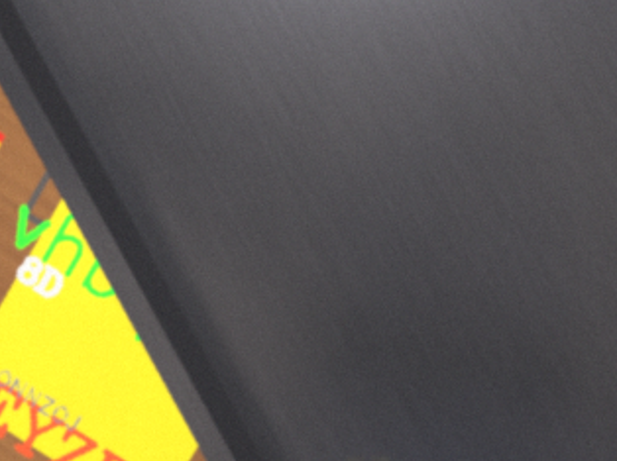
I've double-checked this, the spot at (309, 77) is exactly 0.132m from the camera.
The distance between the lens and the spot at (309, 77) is 0.132m.
